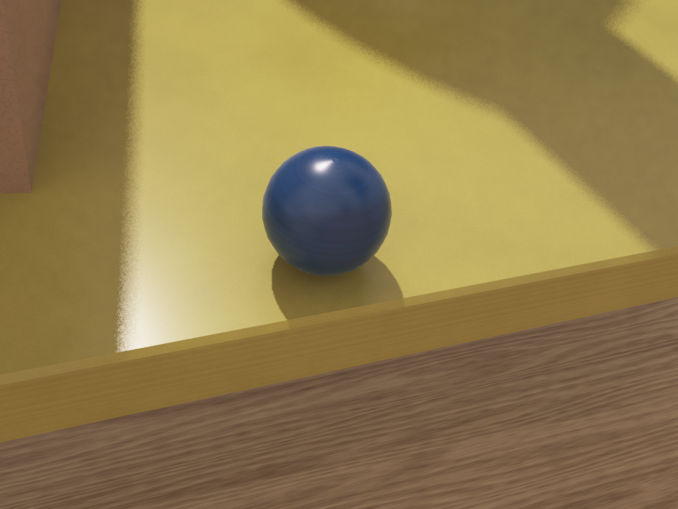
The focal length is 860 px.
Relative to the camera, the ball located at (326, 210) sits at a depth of 9.6 in.
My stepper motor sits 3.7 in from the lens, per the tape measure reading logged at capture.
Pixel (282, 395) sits 54.2 in from the camera.
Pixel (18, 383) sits 9.1 in from the camera.
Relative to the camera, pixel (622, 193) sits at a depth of 12.7 in.
